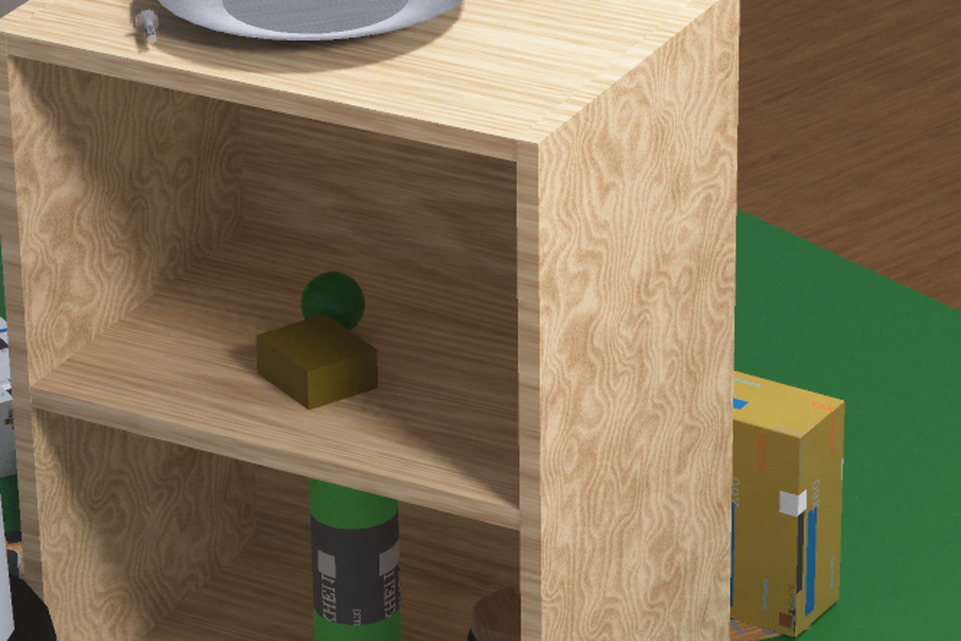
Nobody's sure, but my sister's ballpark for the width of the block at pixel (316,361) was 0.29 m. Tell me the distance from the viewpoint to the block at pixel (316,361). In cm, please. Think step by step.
True size: about 7.3 cm
Edges: (265, 378), (369, 345)
Apparent size = sqrt((369 - 265)^2 + (378 - 345)^2) = 109 px
Focal length: about 4560 px
Distance = focal length * true size / apparent size = 4560 * 7.3 / 109 = 305.4 cm
